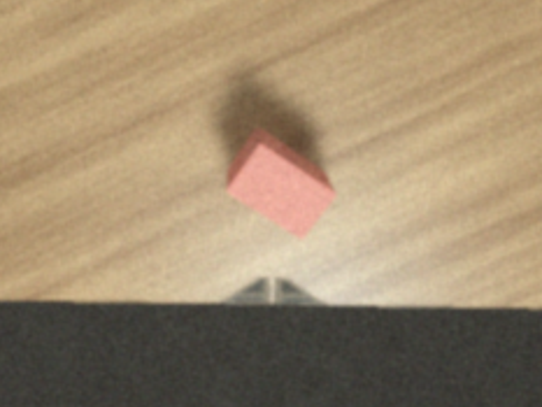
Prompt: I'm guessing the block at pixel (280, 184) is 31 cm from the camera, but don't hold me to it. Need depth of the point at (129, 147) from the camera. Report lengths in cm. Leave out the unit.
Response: 25.1

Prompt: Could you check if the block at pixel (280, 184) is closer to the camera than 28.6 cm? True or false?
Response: True

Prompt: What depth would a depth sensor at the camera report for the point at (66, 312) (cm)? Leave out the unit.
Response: 7.3

